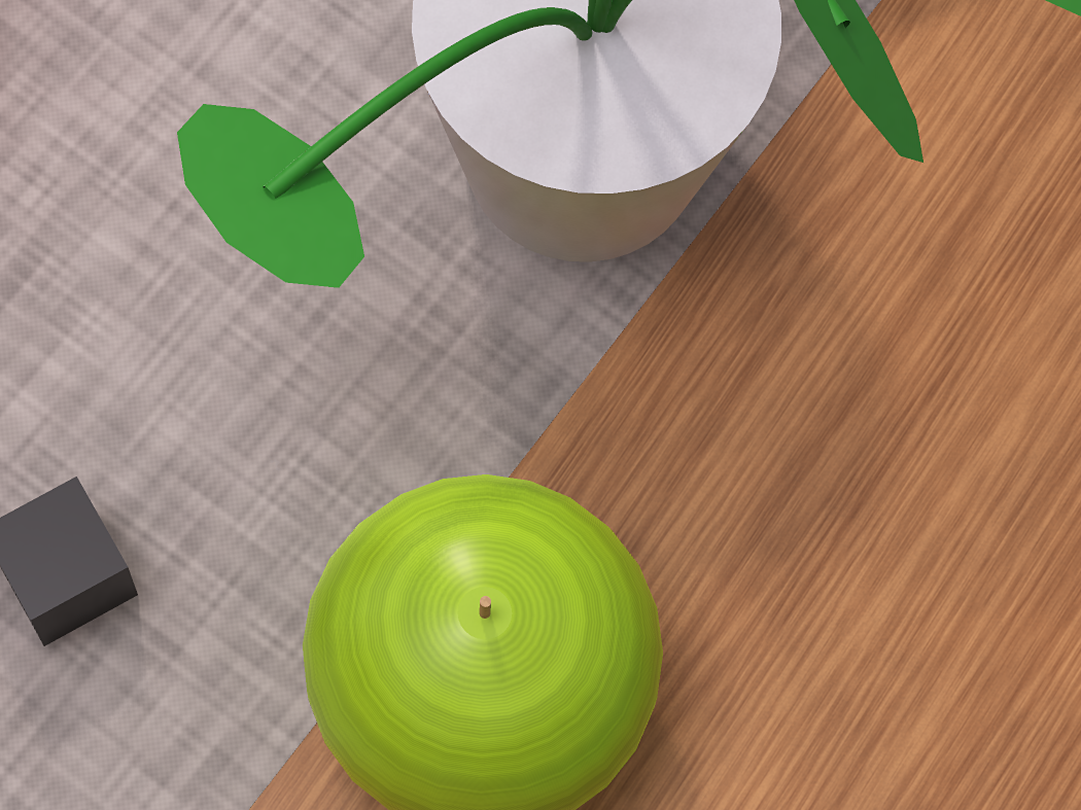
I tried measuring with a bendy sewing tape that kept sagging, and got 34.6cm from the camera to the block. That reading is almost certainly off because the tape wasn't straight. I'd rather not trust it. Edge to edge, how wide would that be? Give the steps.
Depth ~ 74.1 cm
Endpoints: (11, 587), (109, 534)
Apparent size = sqrt((109 - 11)**2 + (587 - 534)**2) = 111 px
Focal length ~ 3090 px
Actual size = depth * apparent size / focal length = 74.1 * 111 / 3090 = 2.7 cm
